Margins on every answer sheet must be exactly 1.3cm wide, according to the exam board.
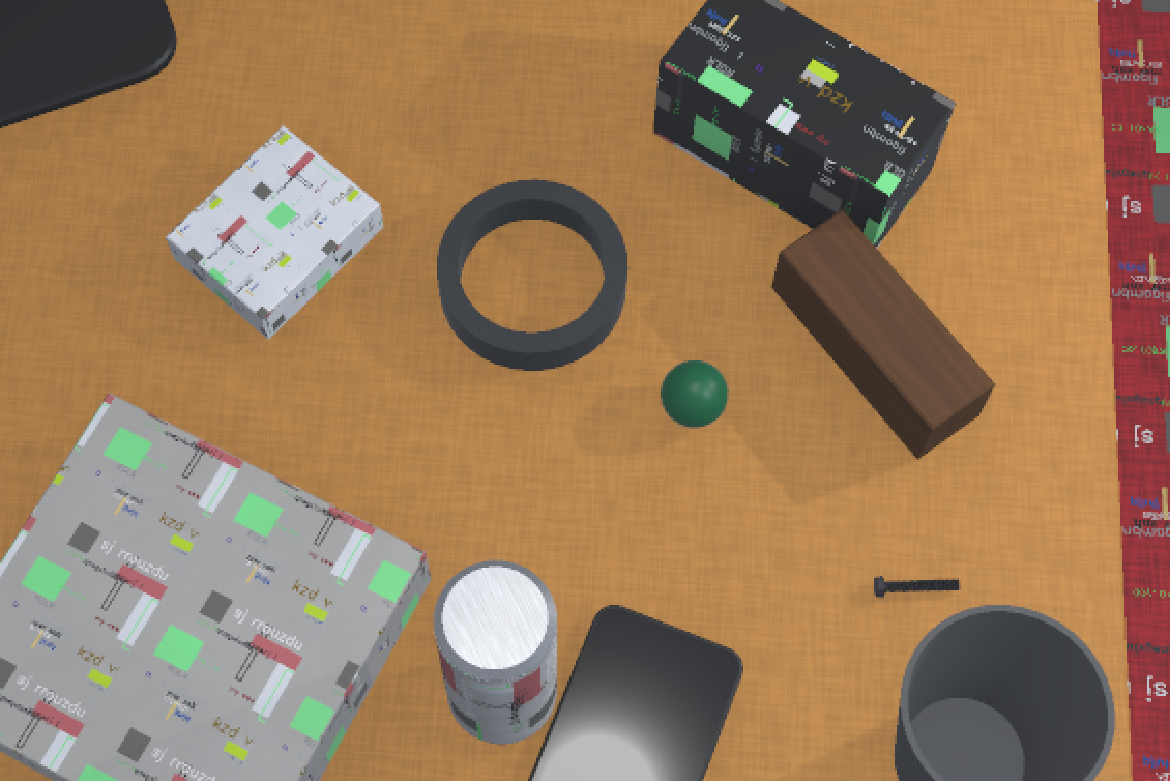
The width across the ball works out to 3.3cm.
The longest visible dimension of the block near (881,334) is 12.4cm.
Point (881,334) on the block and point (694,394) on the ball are 9.7cm apart.
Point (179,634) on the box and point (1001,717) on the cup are 39.3cm apart.
